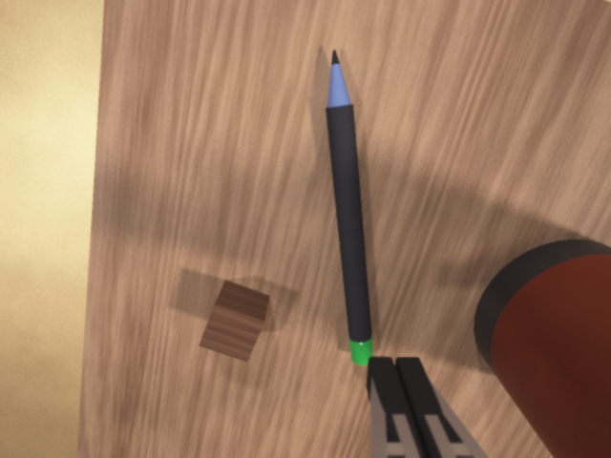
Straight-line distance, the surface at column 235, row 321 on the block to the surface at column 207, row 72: 8 cm.
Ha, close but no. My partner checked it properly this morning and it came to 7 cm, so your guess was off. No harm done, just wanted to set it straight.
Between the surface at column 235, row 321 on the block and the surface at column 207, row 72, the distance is 7 cm.
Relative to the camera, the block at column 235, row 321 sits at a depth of 11 cm.
